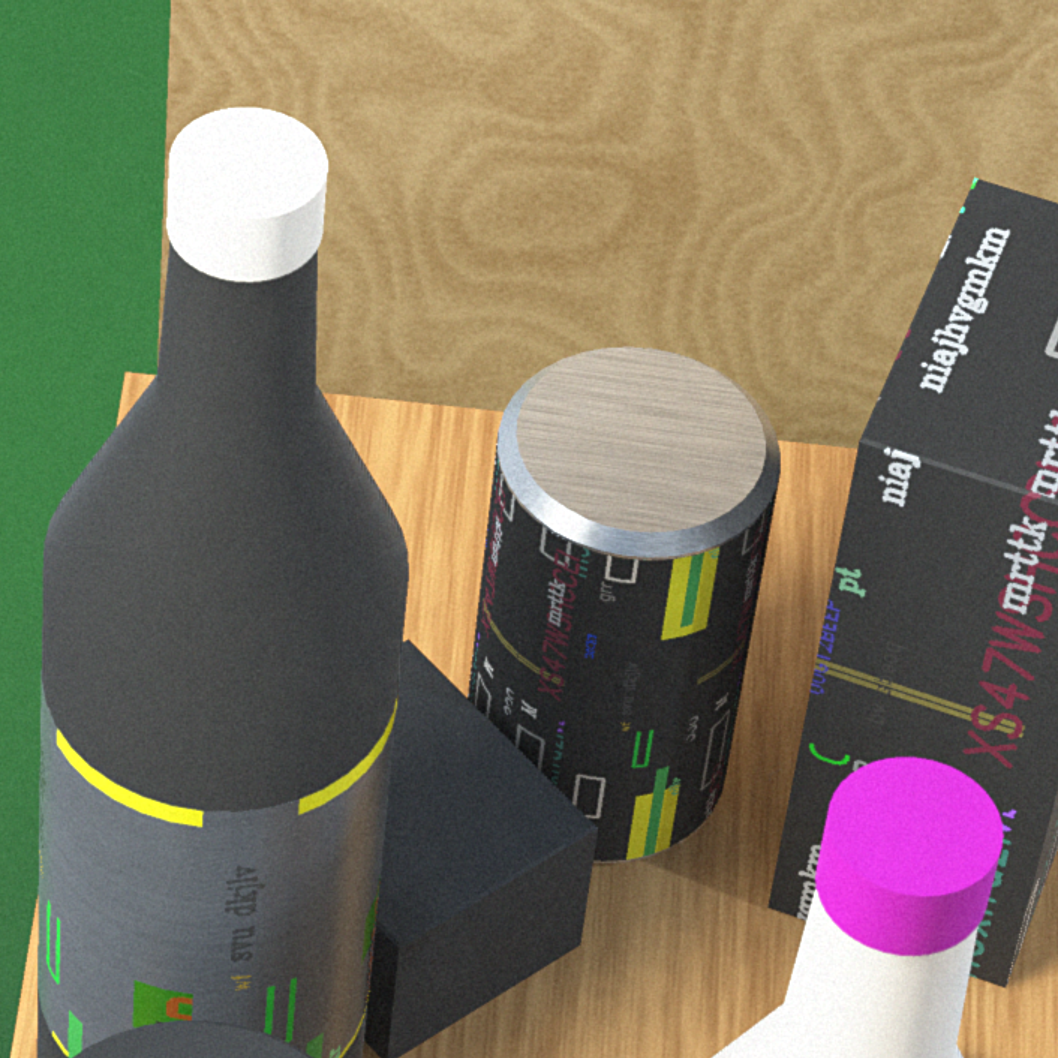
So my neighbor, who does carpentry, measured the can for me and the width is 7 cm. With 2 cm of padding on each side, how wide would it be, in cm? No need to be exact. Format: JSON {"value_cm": 11}
